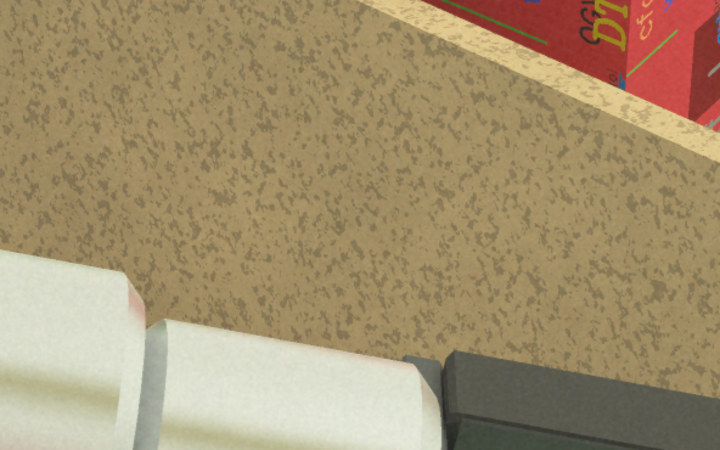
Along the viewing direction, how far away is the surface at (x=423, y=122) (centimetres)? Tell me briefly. Looks like 99.7 cm.
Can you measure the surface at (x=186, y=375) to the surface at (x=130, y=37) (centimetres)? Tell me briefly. Close to 32.9 cm.
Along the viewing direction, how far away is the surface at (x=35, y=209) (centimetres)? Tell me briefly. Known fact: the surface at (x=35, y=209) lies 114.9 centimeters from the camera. 114.9 cm, going by the figure you gave.
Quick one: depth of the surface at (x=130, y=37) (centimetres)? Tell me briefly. 110.9 cm from the camera.
